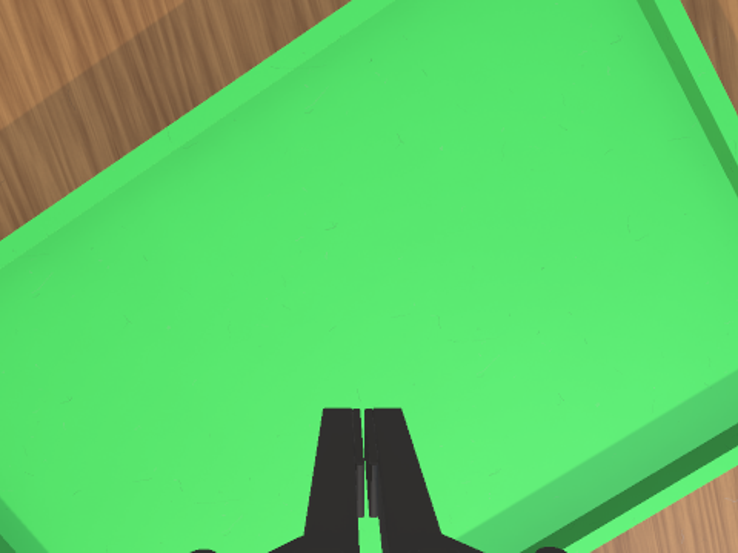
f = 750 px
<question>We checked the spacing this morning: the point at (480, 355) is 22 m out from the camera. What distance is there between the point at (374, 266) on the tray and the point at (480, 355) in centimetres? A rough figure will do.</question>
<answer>4 cm.</answer>
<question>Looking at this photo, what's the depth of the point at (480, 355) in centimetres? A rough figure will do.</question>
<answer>I think there's been a mix-up: it looks like 22 cm, not 22 m.</answer>
